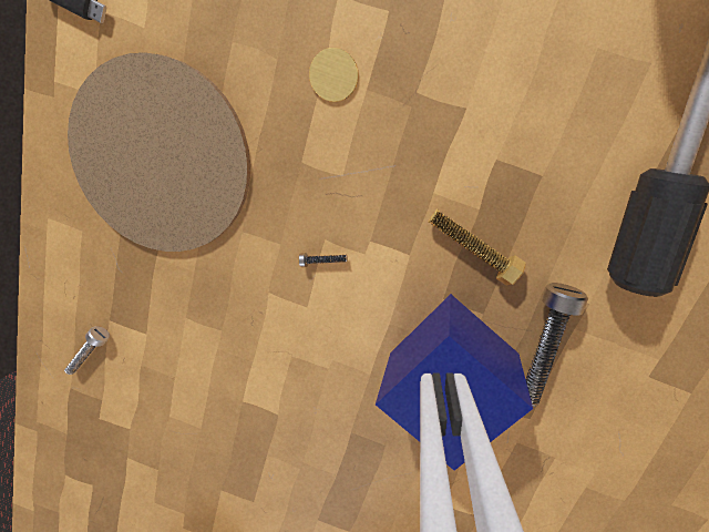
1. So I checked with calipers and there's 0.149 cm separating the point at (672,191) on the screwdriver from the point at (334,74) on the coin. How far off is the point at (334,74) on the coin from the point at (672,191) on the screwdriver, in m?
0.149 cm can't be right. It looks like about 0.149 metres.
